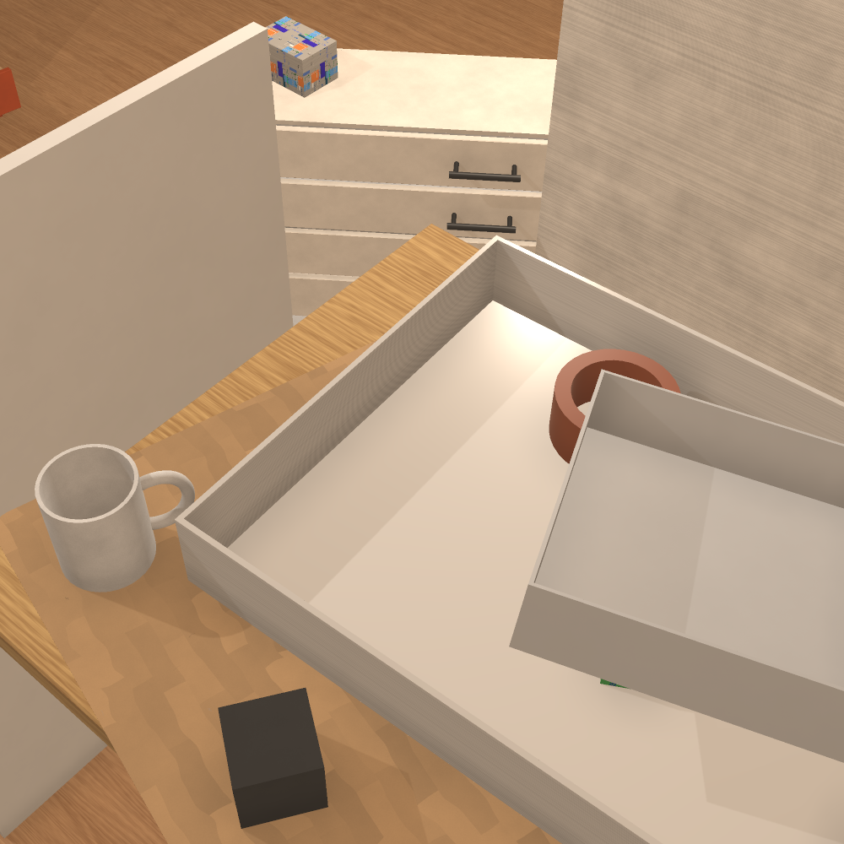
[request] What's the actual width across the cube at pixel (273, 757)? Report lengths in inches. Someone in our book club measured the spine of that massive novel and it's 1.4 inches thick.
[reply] 2.2 inches
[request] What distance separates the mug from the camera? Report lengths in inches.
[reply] 33.4 inches
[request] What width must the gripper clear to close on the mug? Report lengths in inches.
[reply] 4.1 inches
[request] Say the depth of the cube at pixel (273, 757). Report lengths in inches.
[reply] 29.3 inches
